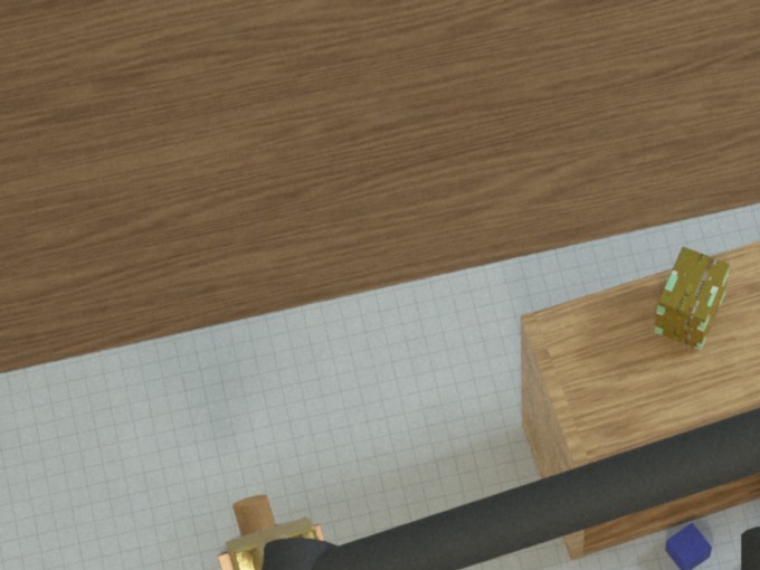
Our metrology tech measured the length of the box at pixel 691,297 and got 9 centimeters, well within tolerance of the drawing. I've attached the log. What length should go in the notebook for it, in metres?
0.09 metres
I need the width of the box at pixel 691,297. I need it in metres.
approximately 0.05 metres
